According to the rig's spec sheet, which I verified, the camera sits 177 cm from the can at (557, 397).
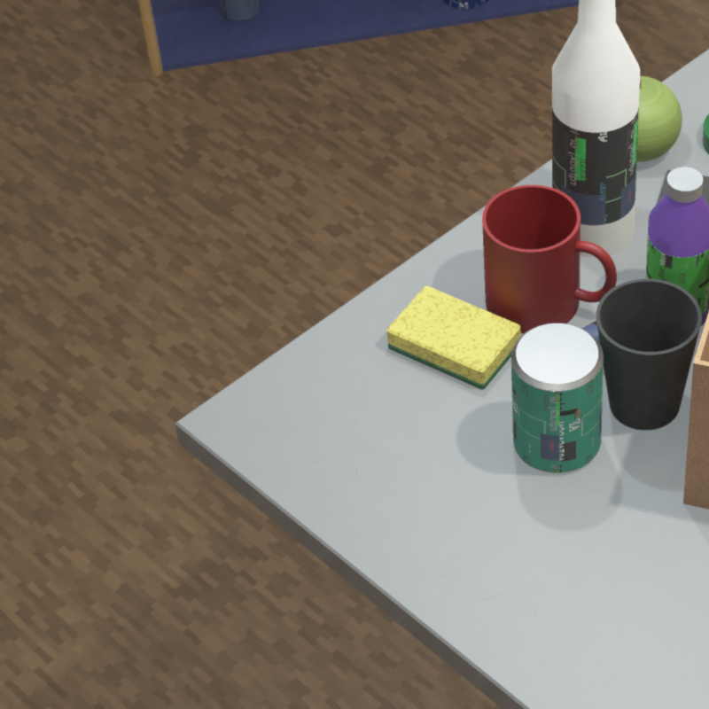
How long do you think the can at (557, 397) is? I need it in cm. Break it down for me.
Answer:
Depth = 177.0 cm (given)
Opposite edges: (557, 323), (557, 472)
Apparent size = 472 - 323 = 149 px
Focal length: about 2030 px
True size = depth * apparent size / focal length = 177.0 * 149 / 2030 = 13.0 cm
